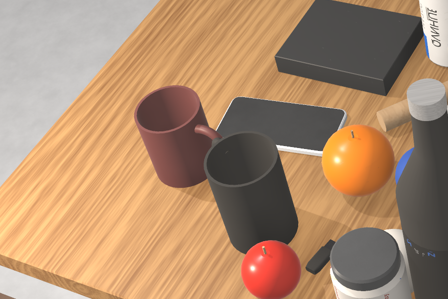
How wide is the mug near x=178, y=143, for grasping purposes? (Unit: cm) 7.5
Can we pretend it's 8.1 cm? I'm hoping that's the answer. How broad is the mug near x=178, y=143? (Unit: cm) 7.5
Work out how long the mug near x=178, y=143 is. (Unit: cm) 11.5
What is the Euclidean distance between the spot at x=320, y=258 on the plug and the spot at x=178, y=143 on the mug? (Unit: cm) 20.3
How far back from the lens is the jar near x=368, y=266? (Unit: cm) 95.7
